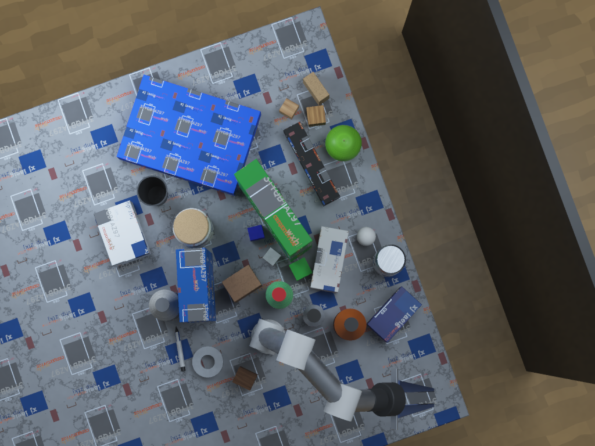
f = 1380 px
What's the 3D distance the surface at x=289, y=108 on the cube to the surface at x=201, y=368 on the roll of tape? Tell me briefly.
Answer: 2 feet
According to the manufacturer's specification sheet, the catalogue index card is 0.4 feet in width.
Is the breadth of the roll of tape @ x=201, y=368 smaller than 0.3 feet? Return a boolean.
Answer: True
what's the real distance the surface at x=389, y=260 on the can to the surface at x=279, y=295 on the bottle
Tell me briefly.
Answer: Looks like 0.8 feet.
